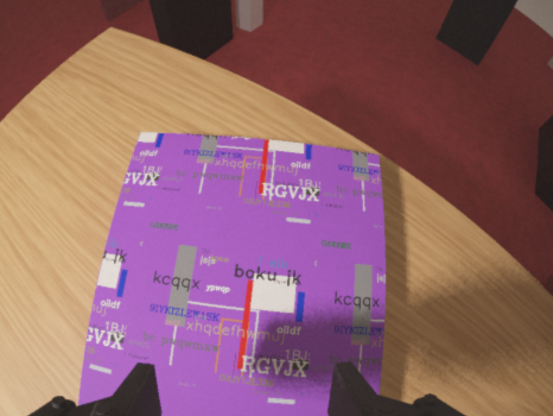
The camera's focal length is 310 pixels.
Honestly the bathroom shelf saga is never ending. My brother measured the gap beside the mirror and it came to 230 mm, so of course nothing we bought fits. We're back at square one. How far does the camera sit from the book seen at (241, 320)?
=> 149 mm
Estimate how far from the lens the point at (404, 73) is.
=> 1467 mm
